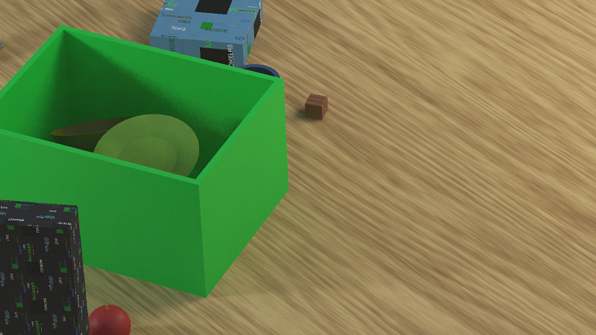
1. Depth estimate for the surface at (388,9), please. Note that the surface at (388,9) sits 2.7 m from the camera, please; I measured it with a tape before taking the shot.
2.7 m
